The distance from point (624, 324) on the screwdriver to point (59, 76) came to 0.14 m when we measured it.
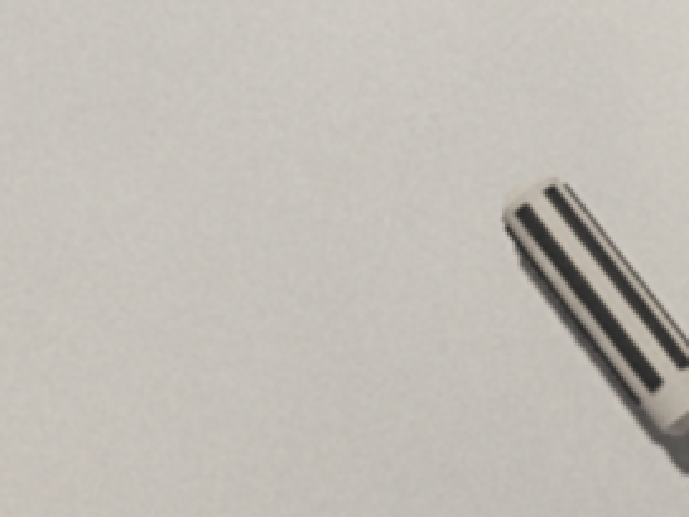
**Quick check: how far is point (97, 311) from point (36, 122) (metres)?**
0.046

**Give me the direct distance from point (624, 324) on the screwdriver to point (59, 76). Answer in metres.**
0.14

